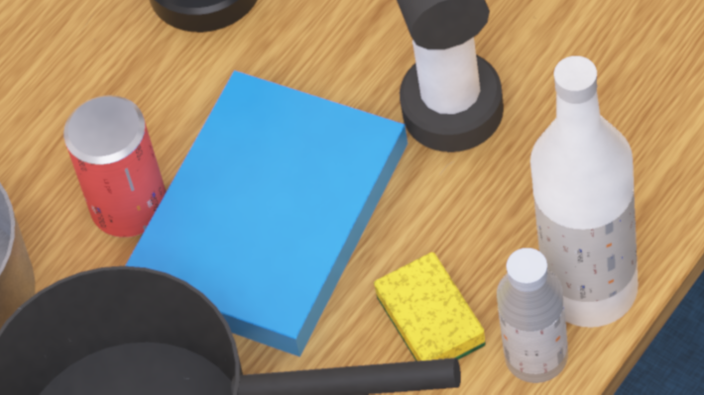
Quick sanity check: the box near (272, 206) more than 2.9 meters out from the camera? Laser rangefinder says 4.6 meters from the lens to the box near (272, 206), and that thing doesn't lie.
yes
